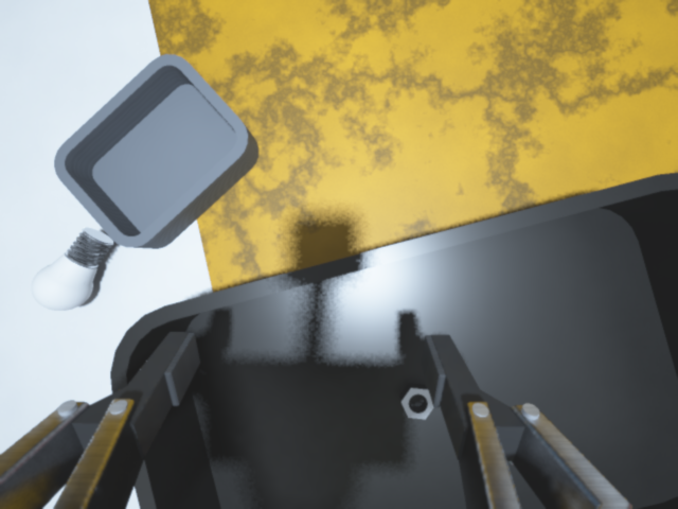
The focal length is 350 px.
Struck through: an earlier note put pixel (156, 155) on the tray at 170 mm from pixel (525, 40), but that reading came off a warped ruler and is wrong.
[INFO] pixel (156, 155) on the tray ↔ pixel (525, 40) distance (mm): 227
